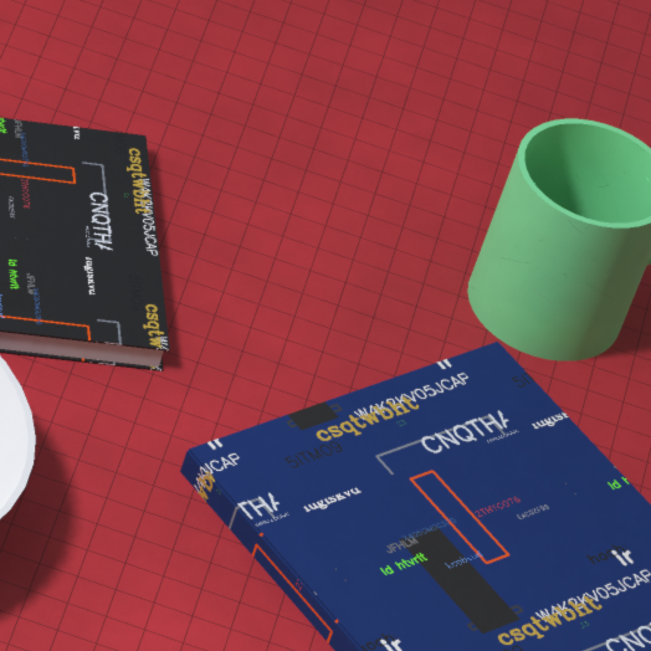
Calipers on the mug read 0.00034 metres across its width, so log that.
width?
I think there's been a mix-up: it looks like 0.07 metres, not 0.00034 metres.

